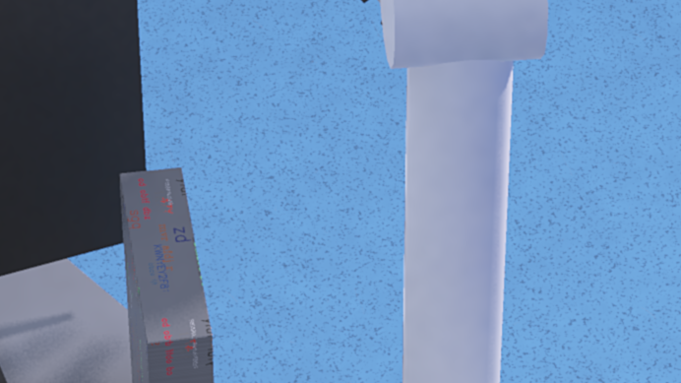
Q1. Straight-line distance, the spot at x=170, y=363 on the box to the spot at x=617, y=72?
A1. Just about 1.98 m.

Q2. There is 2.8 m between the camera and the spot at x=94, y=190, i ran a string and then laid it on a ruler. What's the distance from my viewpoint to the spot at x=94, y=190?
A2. 2.8 m, as you mentioned.

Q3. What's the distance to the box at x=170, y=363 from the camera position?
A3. 2.53 m.

